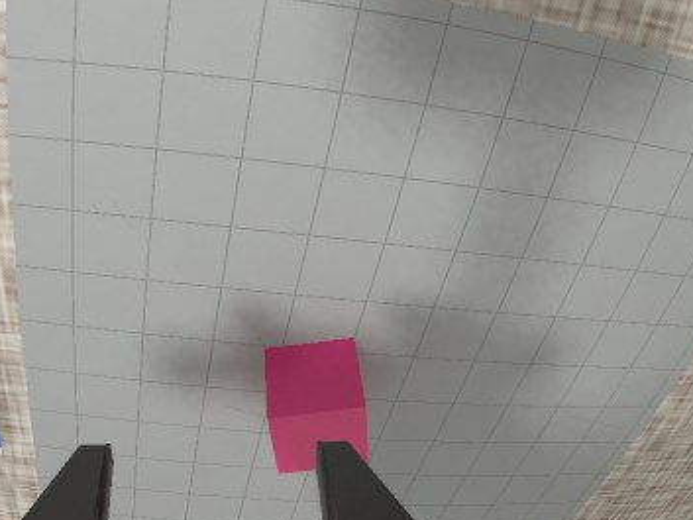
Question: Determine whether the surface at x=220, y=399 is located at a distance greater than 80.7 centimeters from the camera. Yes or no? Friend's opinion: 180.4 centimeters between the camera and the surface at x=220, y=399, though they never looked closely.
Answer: no

